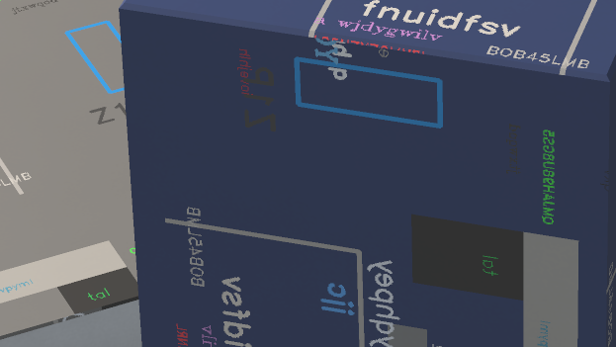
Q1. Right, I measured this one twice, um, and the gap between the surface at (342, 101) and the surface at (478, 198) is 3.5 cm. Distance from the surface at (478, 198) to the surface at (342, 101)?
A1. From what you told me, 3.5 cm.

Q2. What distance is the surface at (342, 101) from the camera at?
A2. That's 87.4 cm.

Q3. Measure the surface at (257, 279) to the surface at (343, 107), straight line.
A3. Straight line: 5.3 cm.

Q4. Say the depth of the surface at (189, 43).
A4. Depth: 87.8 cm.

